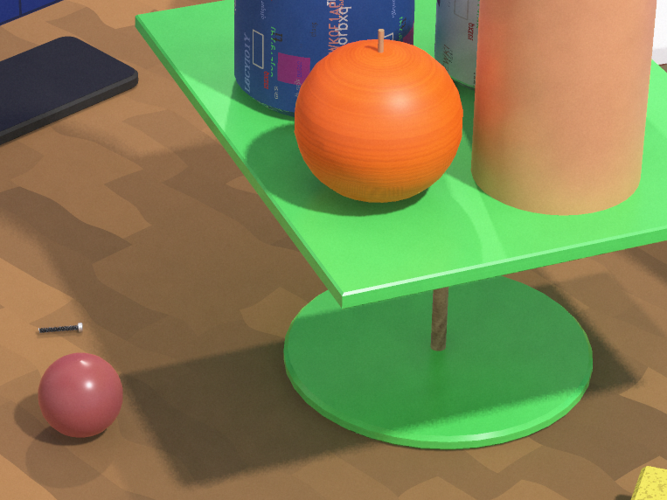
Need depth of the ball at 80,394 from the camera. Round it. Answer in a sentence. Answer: The camera is 120 centimetres from the ball at 80,394.
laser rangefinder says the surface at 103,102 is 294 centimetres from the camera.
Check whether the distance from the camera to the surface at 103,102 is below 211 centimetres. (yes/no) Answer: No.
